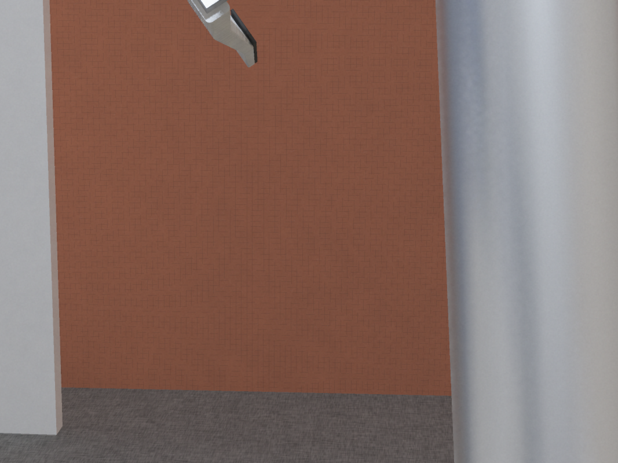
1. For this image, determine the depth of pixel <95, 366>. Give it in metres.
3.188
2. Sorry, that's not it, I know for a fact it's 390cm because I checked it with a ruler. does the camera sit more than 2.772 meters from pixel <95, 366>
yes
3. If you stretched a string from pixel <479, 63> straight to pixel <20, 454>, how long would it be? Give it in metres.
3.121
